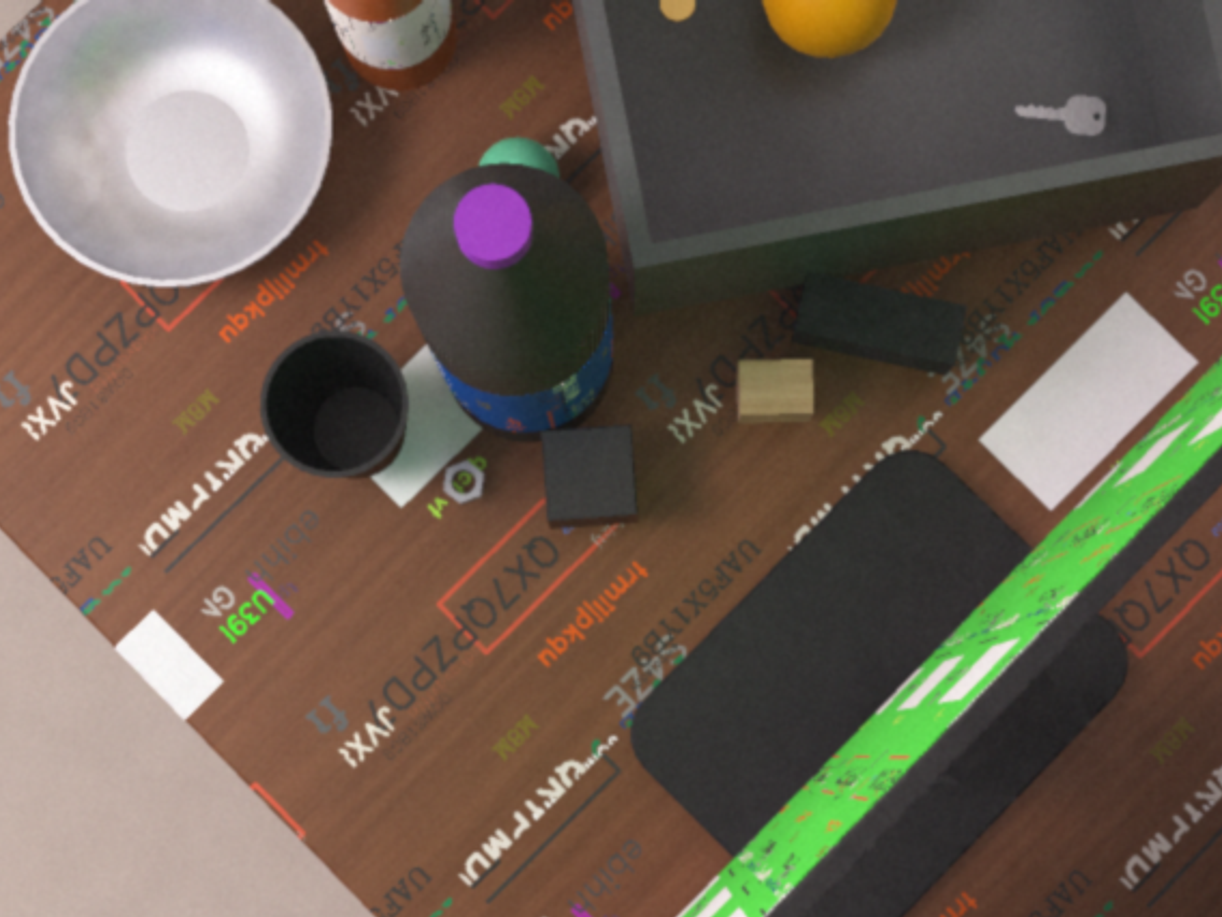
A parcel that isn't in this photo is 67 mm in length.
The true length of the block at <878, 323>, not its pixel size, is 83 mm.
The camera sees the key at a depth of 1213 mm.
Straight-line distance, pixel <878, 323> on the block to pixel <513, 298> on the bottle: 296 mm.
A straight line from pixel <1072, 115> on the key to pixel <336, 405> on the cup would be 413 mm long.
